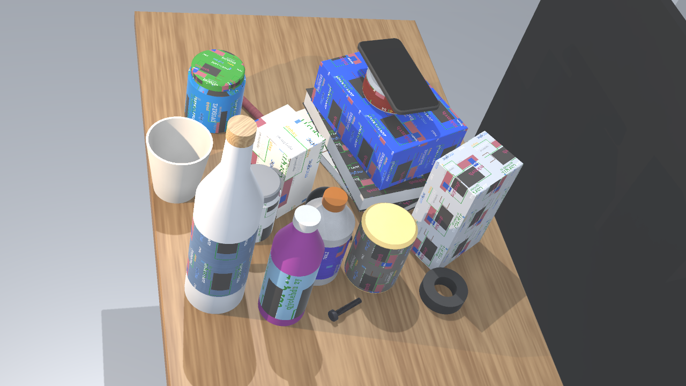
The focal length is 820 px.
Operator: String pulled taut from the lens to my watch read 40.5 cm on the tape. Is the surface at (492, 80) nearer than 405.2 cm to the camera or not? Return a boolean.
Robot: true
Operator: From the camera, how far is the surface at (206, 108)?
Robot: 117.2 cm
